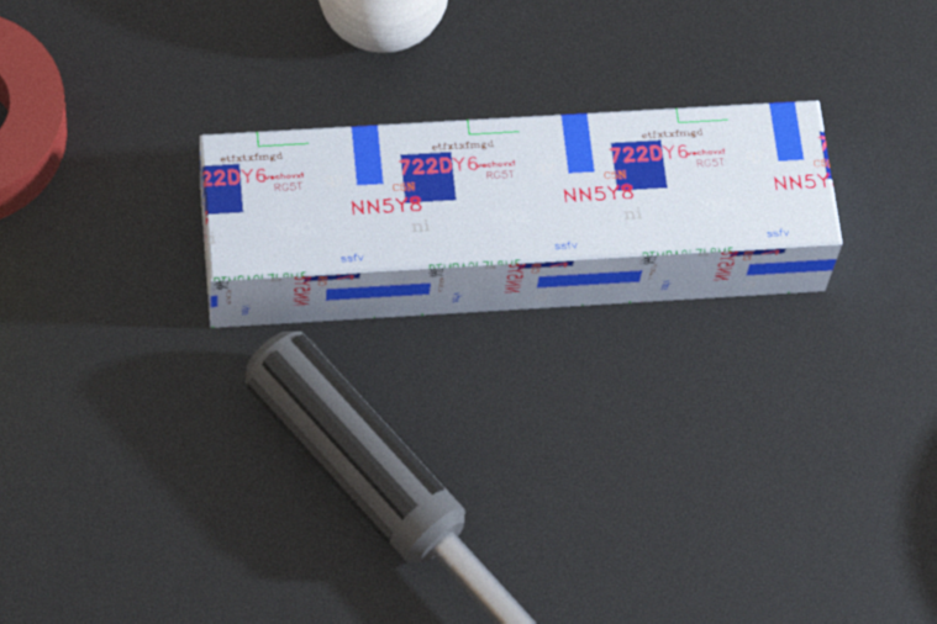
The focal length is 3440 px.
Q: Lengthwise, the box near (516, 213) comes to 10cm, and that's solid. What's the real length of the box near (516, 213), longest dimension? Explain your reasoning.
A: Actual size = 10.0 cm (as stated)
So the length is 10.0 cm.
